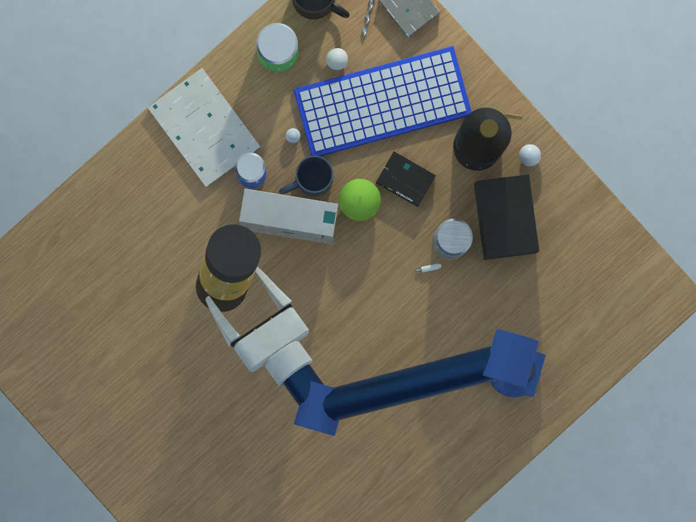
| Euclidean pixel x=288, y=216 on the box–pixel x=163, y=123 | 0.35 m |
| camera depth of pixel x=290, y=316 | 4.21 m |
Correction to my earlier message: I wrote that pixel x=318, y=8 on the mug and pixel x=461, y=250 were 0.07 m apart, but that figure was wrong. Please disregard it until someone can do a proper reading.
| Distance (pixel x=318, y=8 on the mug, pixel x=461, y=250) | 0.53 m |
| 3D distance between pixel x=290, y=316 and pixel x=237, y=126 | 0.5 m |
